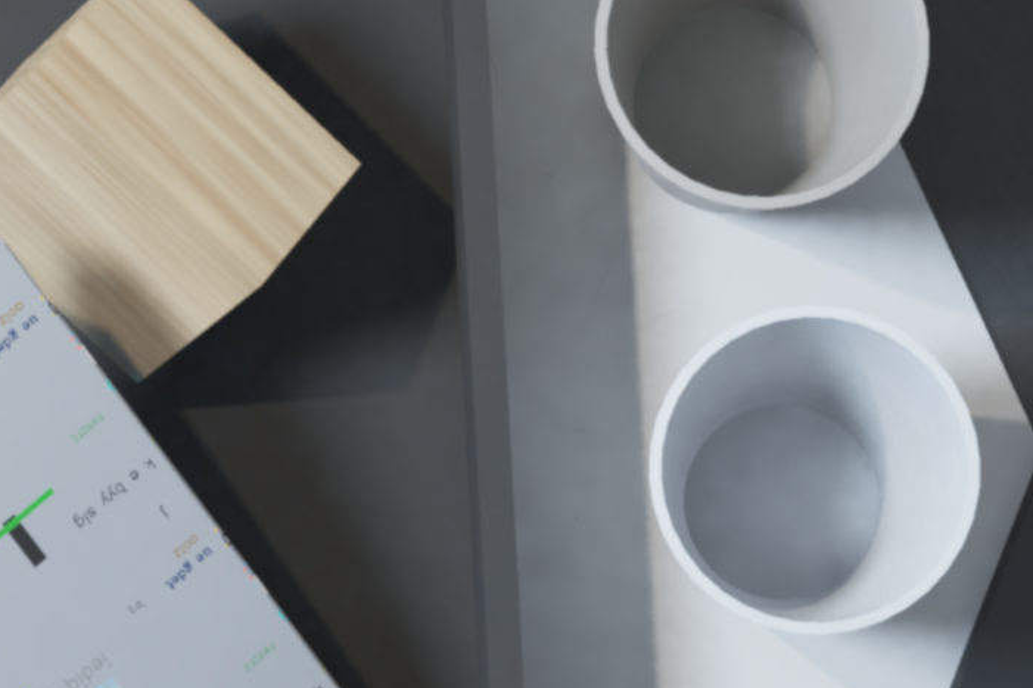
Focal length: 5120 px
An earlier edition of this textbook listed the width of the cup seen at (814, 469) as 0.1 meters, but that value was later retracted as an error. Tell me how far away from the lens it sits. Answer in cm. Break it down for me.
Actual span ≈ 8.8 cm
Edges: (650, 469), (979, 469)
Span in the image = 979 − 650 = 329 px
Distance from the camera = focal length × actual span ÷ span in the image = 5120 × 8.8 ÷ 329 = 136.9 cm
